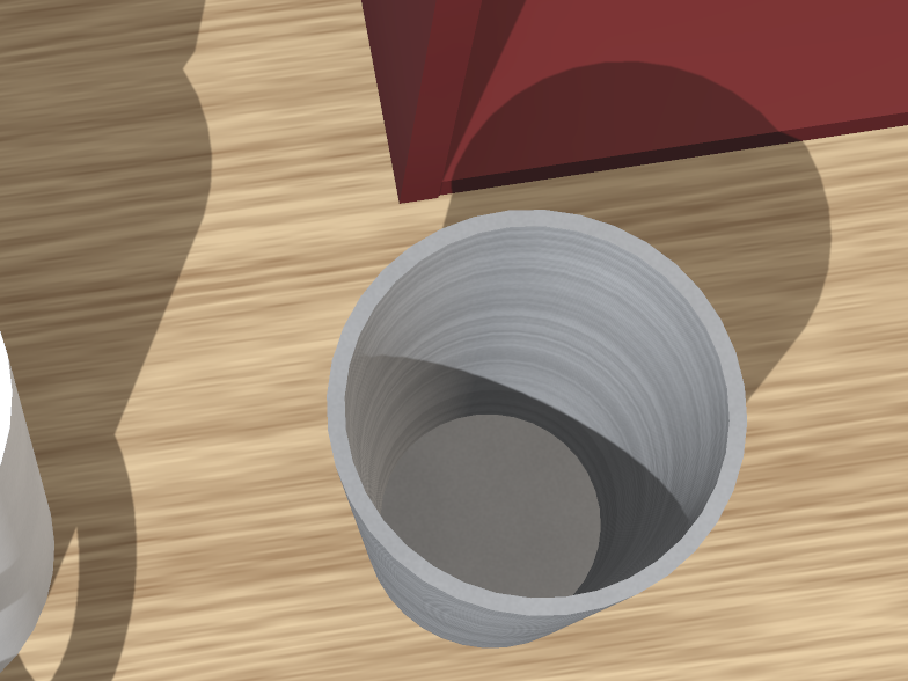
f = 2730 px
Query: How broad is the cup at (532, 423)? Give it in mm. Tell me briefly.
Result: Something like 70 mm.
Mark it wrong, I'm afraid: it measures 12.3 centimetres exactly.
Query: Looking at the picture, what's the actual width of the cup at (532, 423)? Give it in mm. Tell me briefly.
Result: 123 mm
